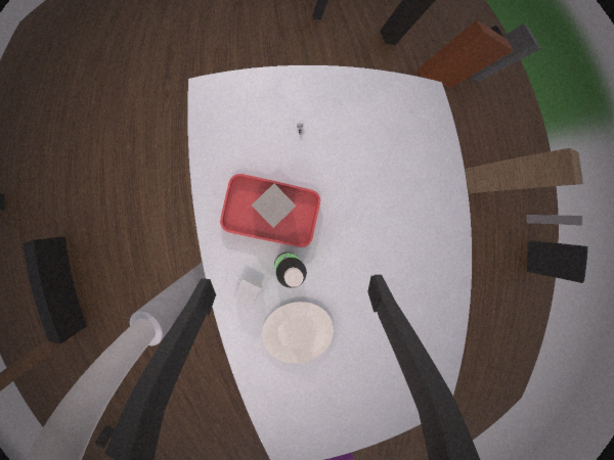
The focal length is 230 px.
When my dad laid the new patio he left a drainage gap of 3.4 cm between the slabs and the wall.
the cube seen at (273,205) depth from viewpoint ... 40.7 cm
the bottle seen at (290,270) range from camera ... 36.6 cm
